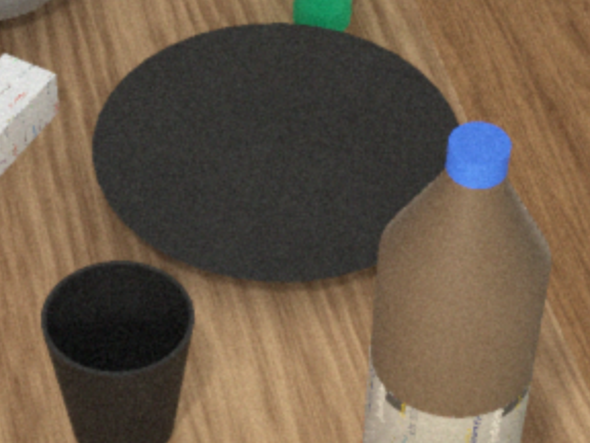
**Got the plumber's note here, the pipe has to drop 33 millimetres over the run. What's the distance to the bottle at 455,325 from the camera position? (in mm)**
1025 millimetres

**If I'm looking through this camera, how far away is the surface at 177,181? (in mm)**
1407 millimetres

